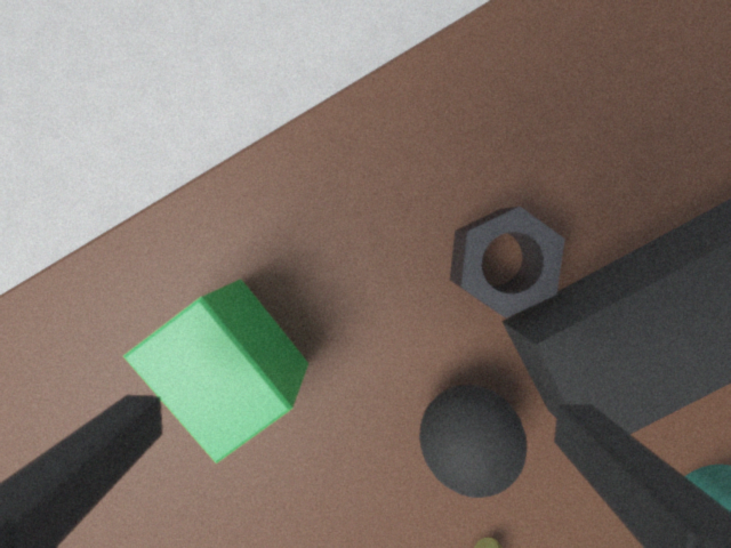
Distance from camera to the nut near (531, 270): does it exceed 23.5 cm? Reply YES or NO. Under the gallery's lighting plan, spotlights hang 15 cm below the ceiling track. NO
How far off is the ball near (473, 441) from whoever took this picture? Roughly 13.8 cm
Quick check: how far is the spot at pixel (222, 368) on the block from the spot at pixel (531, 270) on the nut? Roughly 12.7 cm
